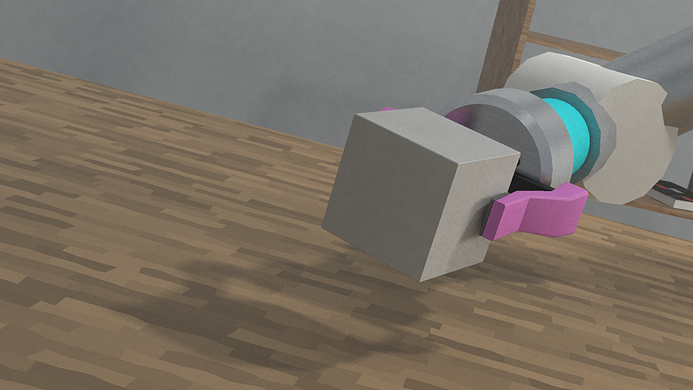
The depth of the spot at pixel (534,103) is 60.8 cm.
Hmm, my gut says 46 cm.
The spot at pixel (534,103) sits 60.8 cm from the camera.
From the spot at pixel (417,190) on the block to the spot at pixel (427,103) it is 367.6 cm.
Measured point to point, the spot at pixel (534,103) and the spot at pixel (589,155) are 9.8 cm apart.
